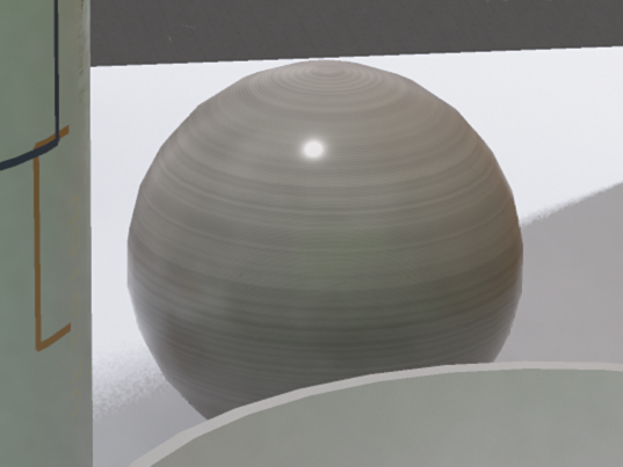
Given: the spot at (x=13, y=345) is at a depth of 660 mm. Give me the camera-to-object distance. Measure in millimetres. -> 660
